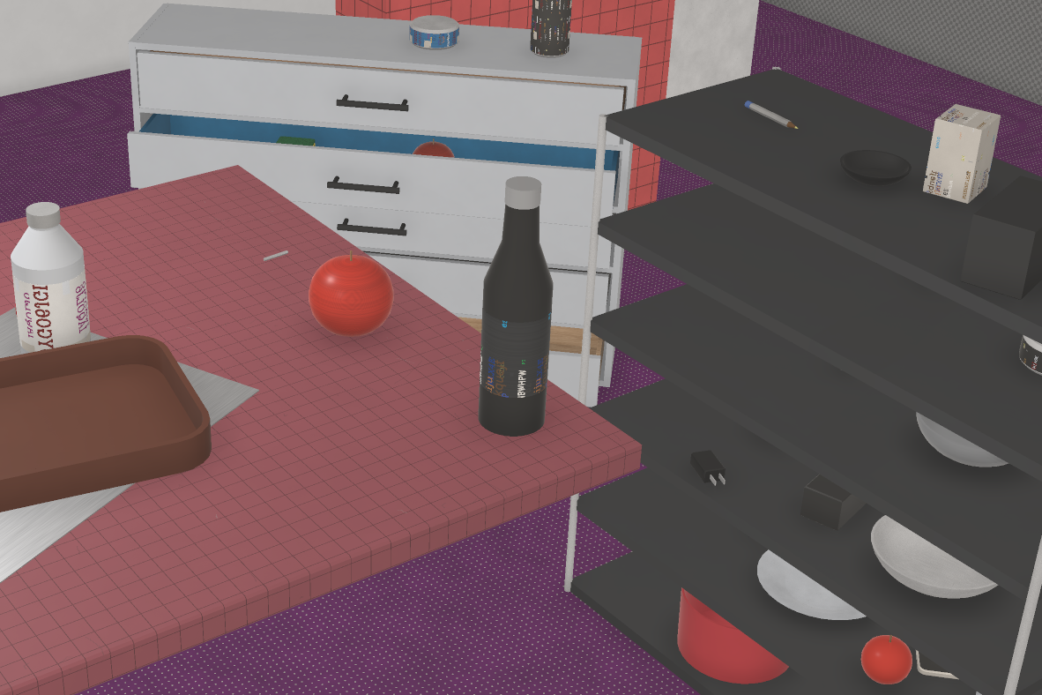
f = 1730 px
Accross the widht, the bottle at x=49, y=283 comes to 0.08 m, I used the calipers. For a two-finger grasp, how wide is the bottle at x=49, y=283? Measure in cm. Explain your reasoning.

Physical size ≈ 8.0 cm (as stated)
So the width is 8.0 cm.
